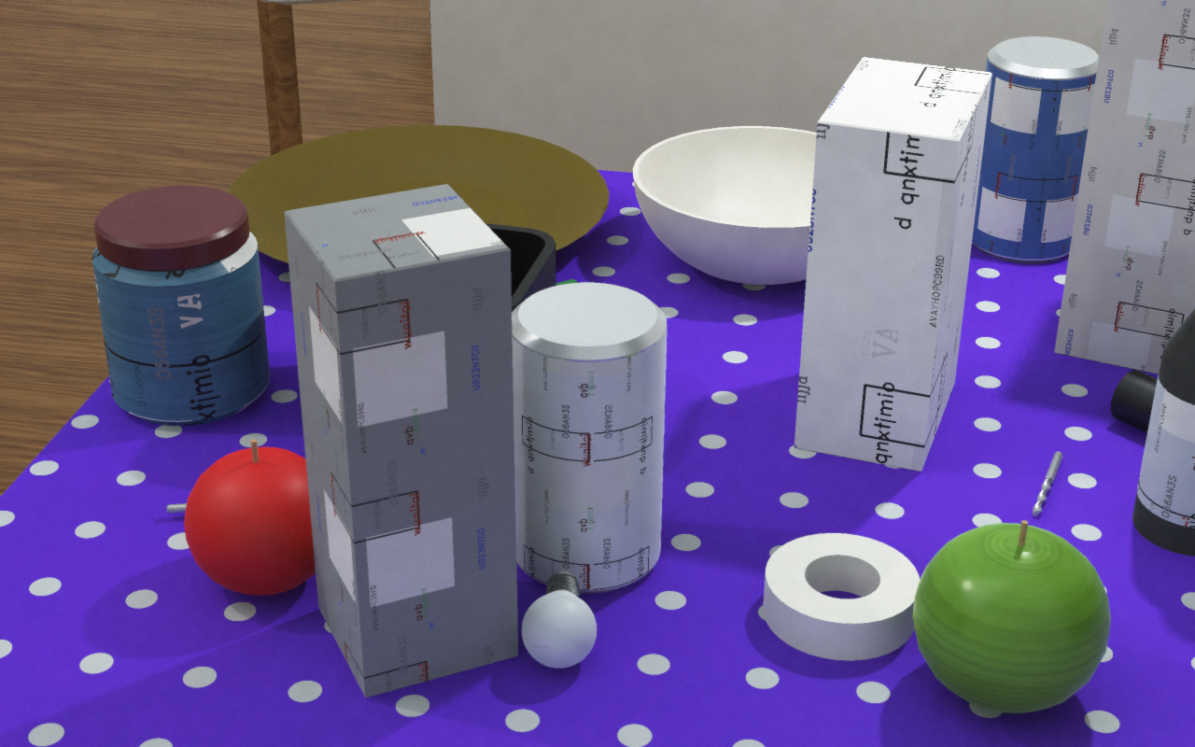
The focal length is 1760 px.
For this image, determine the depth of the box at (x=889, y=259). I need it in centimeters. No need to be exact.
~81 centimeters.
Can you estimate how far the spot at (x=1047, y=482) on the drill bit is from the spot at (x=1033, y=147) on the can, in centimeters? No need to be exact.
~26 centimeters.
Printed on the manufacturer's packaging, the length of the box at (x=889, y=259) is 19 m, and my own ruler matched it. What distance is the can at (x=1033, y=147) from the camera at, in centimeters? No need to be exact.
~102 centimeters.
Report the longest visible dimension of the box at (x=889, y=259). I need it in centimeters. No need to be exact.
It looks closer to 19 centimeters, so I'd double-check that 19 m.
